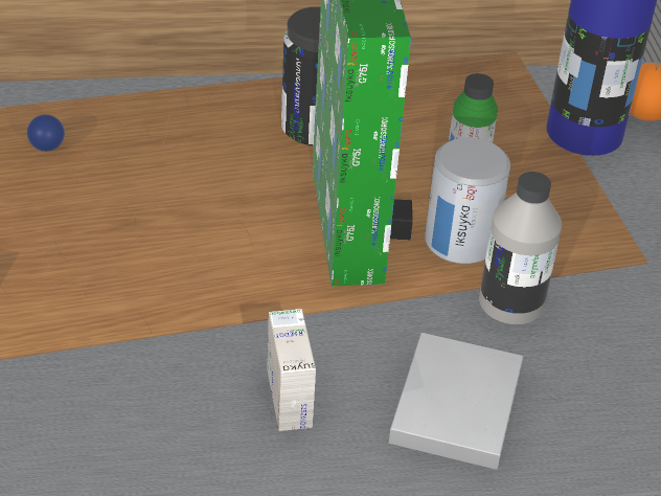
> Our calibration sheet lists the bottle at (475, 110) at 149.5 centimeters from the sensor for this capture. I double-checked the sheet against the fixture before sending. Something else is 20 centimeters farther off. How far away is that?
That comes to 169.5 centimeters.
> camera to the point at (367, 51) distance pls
The depth is 120.6 centimeters.
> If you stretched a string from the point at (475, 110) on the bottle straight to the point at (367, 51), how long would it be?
It comes to 31.6 centimeters.
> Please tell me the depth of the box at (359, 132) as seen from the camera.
Depth: 126.6 centimeters.
